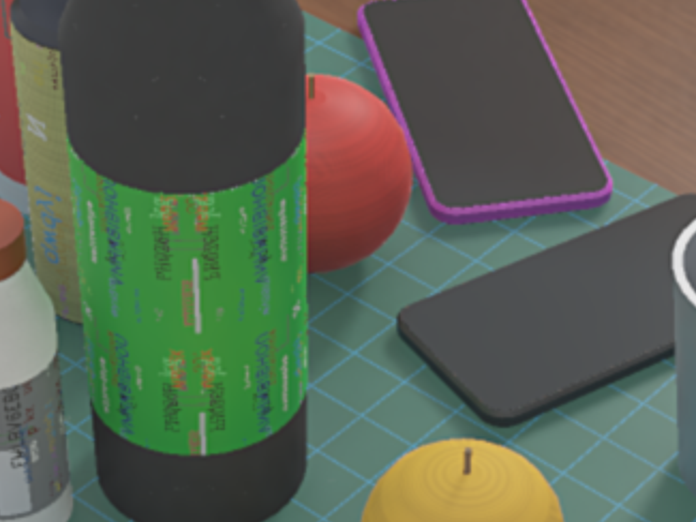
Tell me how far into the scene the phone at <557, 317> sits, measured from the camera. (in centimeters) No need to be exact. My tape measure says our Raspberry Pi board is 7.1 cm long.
89

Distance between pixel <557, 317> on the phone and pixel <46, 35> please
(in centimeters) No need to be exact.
22

